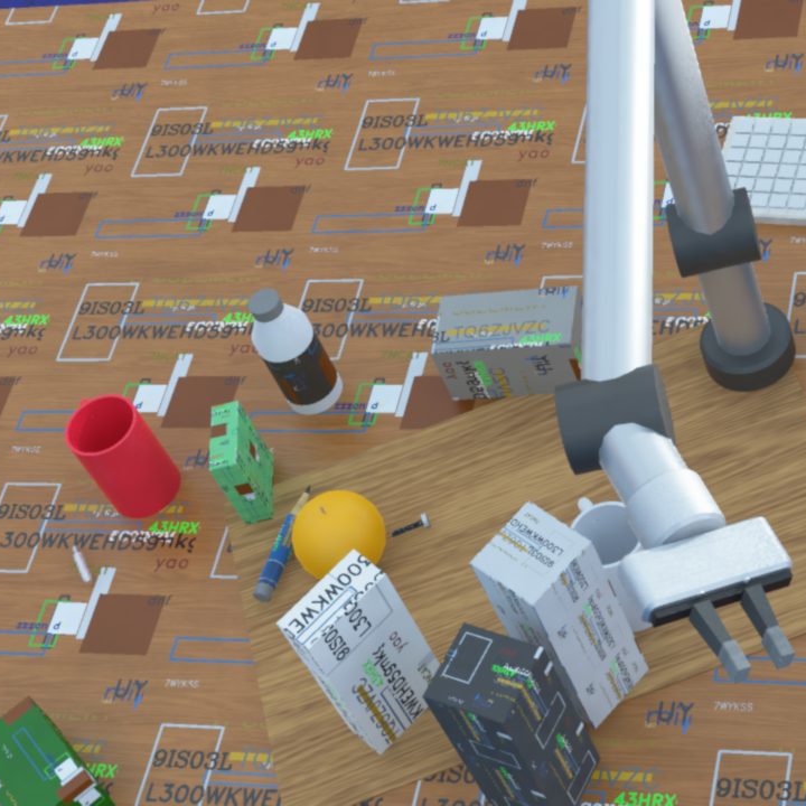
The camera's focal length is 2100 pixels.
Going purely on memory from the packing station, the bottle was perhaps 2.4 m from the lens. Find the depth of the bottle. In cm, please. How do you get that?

Physical size ≈ 5.4 cm
Opposite edges: (266, 364), (317, 336)
Size in the image = sqrt((317 - 266)^2 + (364 - 336)^2) = 58 px
Depth = focal length * physical size / size in the image = 2100 * 5.4 / 58 = 195.5 cm
